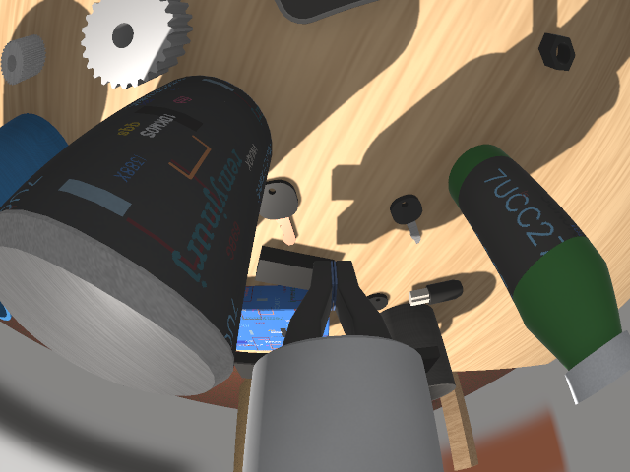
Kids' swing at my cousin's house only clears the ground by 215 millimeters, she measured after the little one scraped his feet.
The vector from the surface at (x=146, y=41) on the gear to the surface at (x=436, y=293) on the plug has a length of 237 millimeters.
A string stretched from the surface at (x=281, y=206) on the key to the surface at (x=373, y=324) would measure 80 millimeters.
